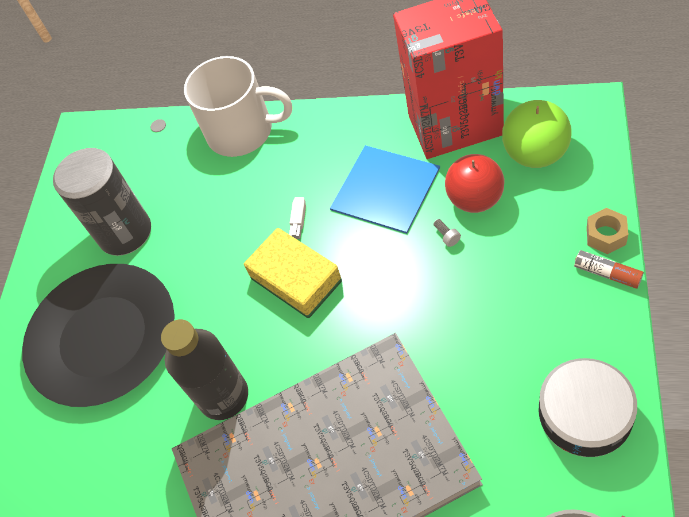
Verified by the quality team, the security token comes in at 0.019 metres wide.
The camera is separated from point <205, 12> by 2.478 metres.
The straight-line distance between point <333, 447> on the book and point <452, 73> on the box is 0.394 metres.
